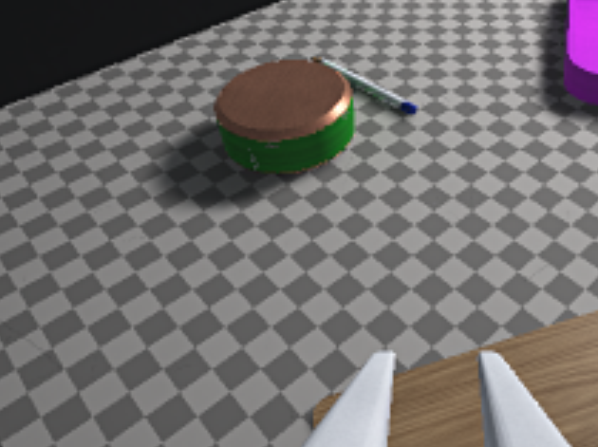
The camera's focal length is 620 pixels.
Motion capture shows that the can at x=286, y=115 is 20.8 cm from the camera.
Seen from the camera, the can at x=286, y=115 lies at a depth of 20.8 cm.
